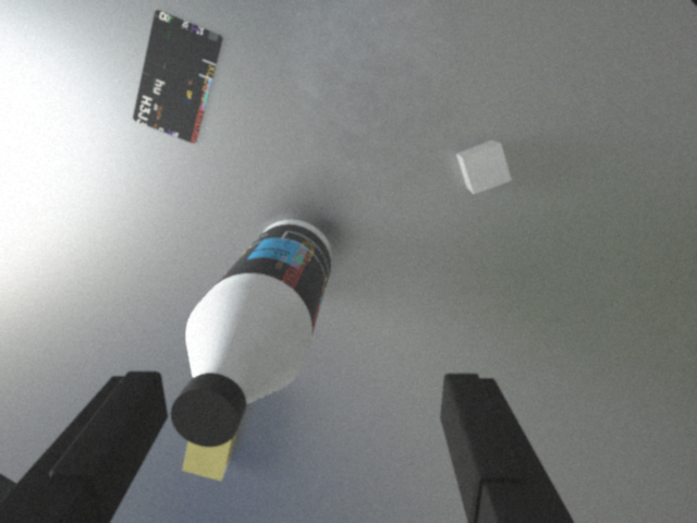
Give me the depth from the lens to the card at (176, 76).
About 365 millimetres

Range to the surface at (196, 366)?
About 228 millimetres

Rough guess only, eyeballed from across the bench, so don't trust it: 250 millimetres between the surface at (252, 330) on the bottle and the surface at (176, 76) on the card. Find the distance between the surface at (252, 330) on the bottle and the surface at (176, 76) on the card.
About 237 millimetres

